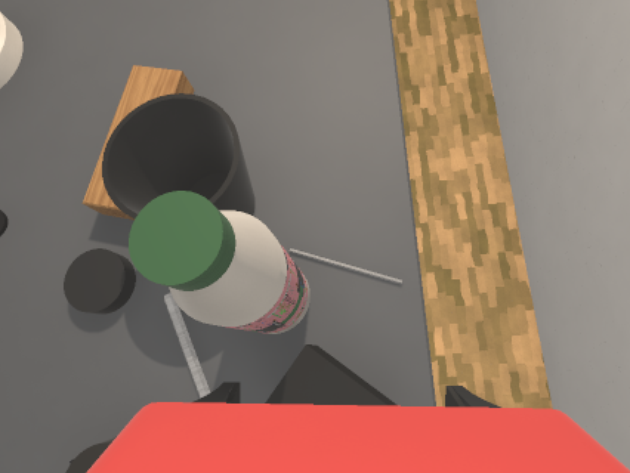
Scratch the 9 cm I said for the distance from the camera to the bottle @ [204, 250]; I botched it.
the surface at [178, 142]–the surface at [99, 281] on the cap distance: 11 cm
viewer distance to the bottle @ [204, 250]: 12 cm
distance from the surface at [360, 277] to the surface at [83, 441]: 20 cm
